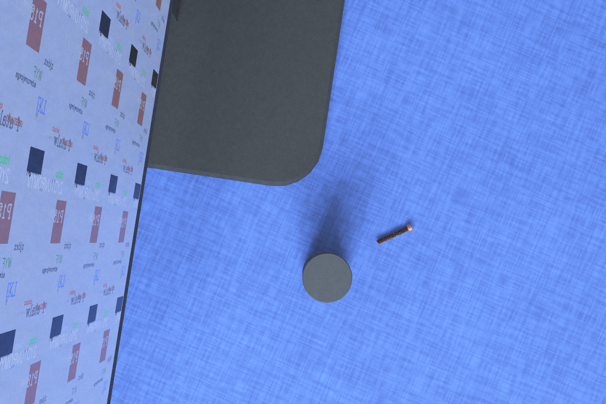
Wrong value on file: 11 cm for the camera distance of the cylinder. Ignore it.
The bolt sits 50 cm from the camera.
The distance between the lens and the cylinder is 44 cm.
